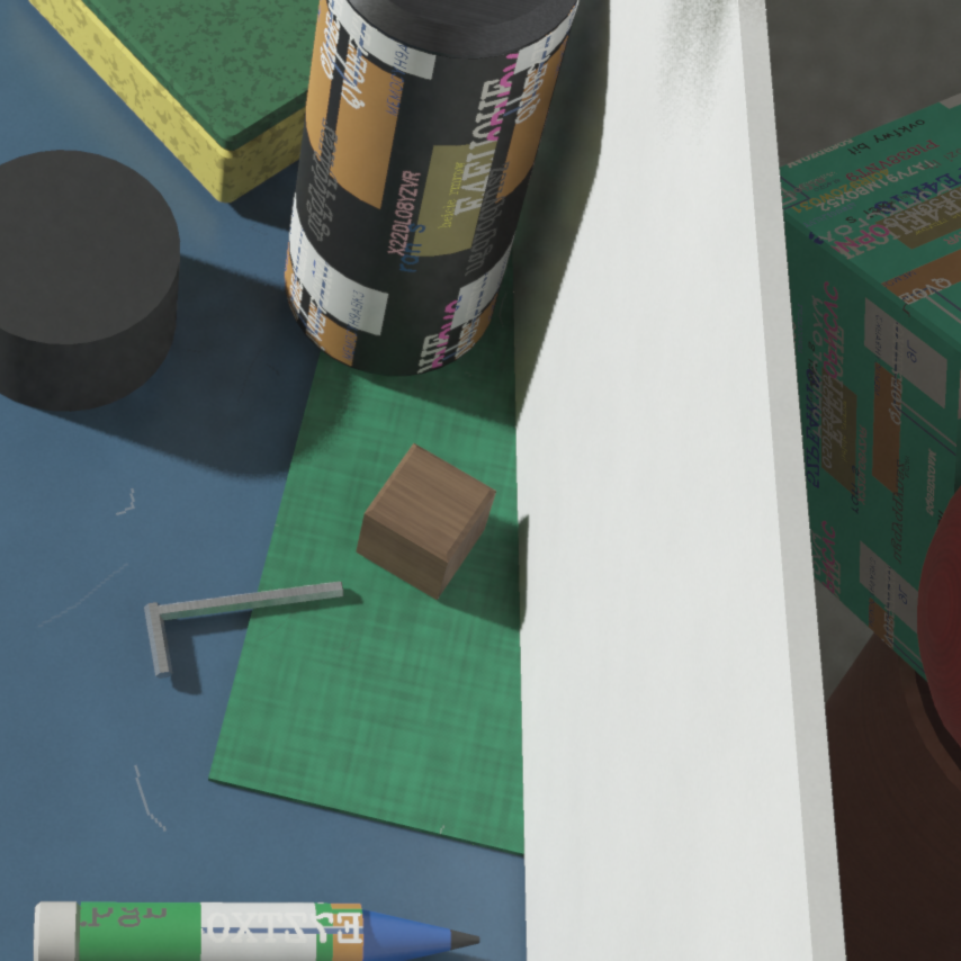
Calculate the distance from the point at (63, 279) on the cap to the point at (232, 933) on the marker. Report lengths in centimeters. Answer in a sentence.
A string stretched from the point at (63, 279) on the cap to the point at (232, 933) on the marker would measure 15.8 centimeters.
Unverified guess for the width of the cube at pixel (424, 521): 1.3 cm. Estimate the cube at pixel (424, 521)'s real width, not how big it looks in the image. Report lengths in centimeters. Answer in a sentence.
Edge to edge, the cube at pixel (424, 521) spans 2.5 centimeters.
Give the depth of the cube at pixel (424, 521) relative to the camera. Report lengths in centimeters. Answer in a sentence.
The cube at pixel (424, 521) is at a depth of 55.5 centimeters.
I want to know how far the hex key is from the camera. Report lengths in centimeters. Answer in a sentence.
The range from the camera to the hex key is 56.1 centimeters.
